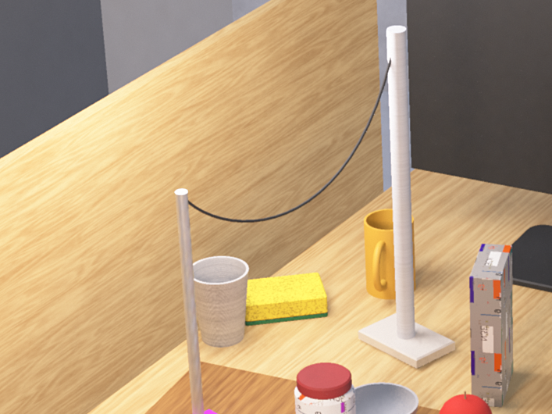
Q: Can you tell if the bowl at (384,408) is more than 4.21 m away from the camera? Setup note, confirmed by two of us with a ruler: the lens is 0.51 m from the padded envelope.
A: no
